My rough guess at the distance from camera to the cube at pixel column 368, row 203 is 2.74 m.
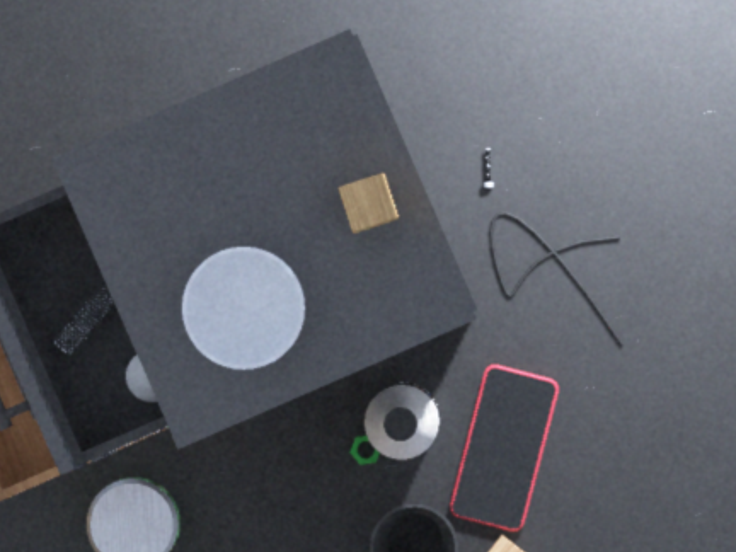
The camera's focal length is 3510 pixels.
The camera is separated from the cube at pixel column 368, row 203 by 2.67 m.
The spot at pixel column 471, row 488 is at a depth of 3.29 m.
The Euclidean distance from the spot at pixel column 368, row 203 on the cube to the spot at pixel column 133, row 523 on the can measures 0.7 m.
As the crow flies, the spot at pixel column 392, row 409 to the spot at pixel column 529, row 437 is 0.23 m.
